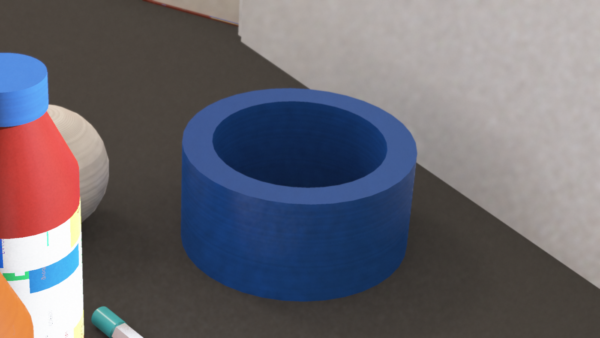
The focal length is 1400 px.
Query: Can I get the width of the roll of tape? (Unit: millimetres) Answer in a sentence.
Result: I'd estimate 99 mm.
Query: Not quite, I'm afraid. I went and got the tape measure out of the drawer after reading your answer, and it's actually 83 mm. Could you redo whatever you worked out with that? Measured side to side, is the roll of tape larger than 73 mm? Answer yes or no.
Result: Yes.
